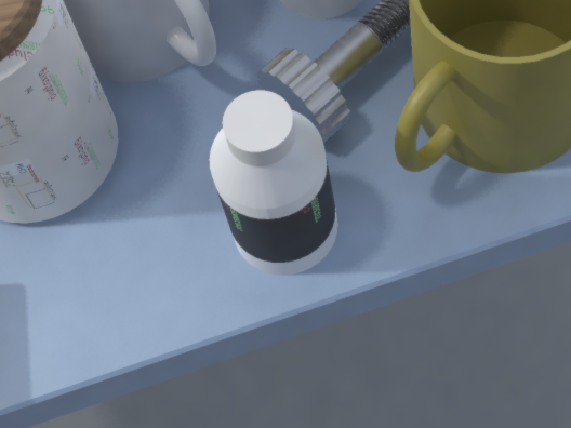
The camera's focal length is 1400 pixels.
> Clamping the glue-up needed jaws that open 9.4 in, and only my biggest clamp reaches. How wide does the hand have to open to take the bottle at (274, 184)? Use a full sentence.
The physical width of the bottle at (274, 184) comes out to 1.9 in.
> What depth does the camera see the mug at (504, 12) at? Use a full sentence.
The mug at (504, 12) sits 28.2 in from the camera.
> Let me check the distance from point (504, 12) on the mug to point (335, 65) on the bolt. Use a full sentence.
The distance from point (504, 12) on the mug to point (335, 65) on the bolt is 3.8 in.
